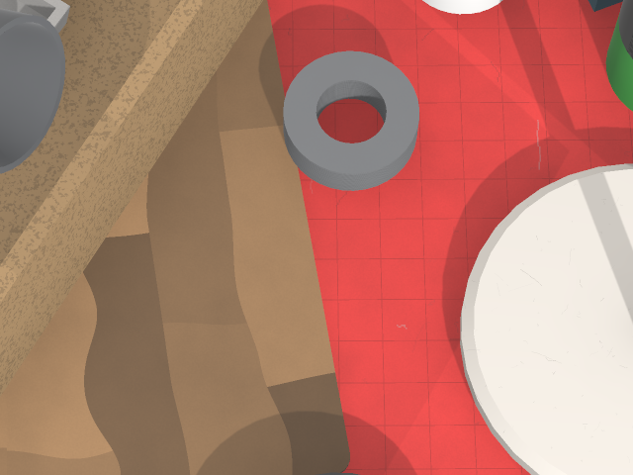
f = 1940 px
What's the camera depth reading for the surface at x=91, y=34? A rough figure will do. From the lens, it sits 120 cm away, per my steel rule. Depth: 120 cm.
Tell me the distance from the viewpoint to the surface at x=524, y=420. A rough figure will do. It's 109 cm away.
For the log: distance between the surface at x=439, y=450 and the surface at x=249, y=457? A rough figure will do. I get 11 cm.
